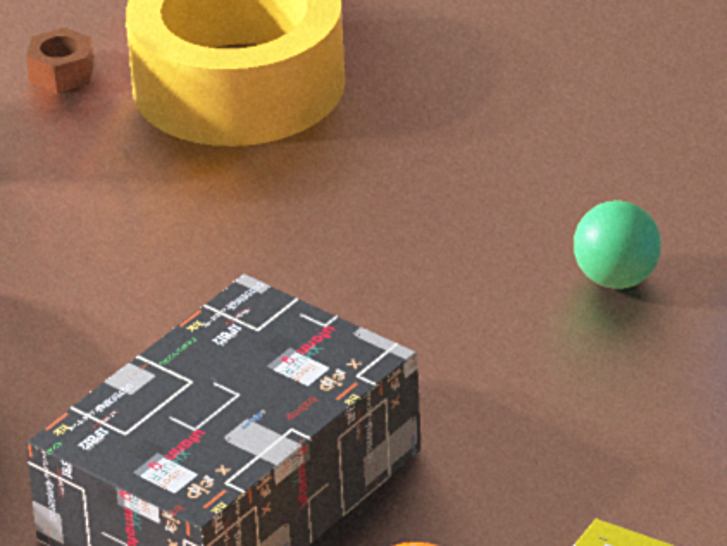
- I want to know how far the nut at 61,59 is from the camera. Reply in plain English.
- Its depth is about 2.25 m.
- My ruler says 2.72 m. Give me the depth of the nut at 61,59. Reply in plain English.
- The stated value is 2.72 m.
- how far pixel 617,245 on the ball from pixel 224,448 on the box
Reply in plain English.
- Straight line: 0.31 m.
